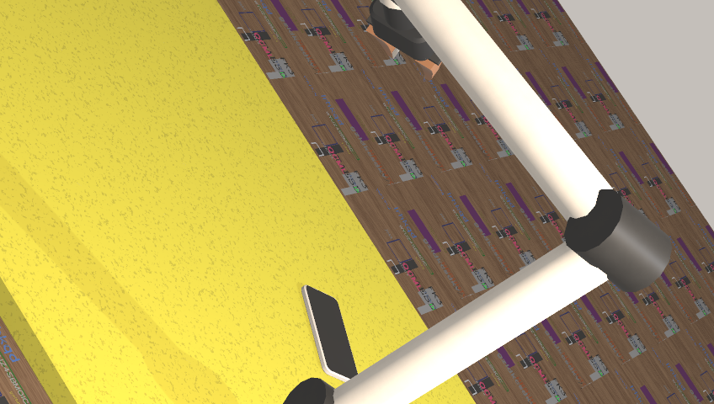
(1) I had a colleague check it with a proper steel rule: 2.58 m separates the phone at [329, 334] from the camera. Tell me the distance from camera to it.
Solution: 2.58 m.
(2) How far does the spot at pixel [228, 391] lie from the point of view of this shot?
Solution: 2.33 m.
